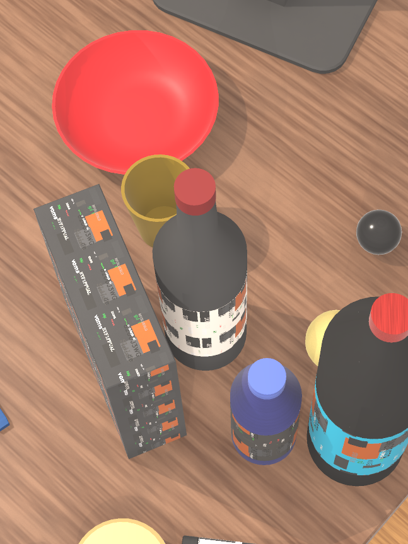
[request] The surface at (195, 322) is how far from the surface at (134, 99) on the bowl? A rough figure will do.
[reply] ~13 in
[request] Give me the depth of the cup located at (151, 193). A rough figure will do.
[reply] ~48 in
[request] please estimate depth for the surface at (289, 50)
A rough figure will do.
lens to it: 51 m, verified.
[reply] Roughly 51 in. The 51 m figure must have the wrong number or unit.
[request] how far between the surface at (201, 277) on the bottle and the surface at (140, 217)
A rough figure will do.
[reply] ~7 in
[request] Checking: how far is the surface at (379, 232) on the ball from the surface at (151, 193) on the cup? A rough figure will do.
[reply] ~9 in
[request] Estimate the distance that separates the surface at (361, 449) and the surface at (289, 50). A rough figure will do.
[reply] ~18 in
